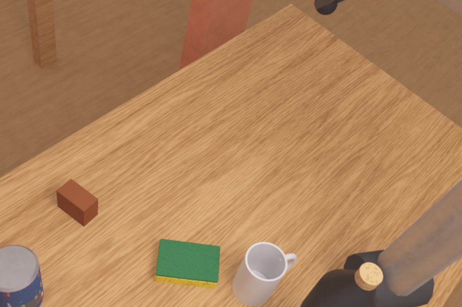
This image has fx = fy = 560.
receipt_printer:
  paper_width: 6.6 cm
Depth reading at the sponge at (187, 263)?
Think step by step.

True span ~ 10.5 cm
Opposite edges: (156, 260), (218, 267)
Span in pixels = sqrt((218 - 156)**2 + (267 - 260)**2) = 62 px
Distance from the camera = focal length * true span / span in pixels = 560 * 10.5 / 62 = 94.8 cm
